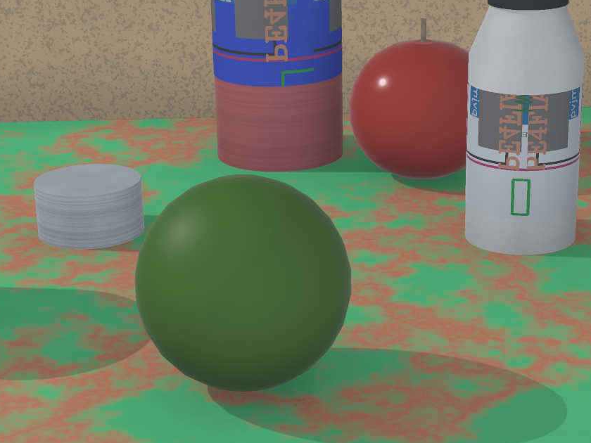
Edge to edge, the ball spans 6.5 cm.
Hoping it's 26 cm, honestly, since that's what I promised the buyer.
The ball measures 6.5 cm across.
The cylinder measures 4.2 cm across.
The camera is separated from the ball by 41.5 cm.
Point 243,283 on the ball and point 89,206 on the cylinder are 17.2 cm apart.
